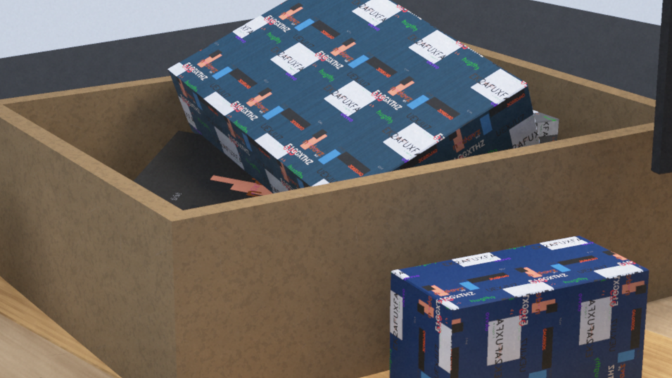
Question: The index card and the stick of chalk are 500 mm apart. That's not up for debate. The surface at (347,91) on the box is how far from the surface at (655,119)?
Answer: 203 mm.

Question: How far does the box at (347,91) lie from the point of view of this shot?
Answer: 1027 mm.

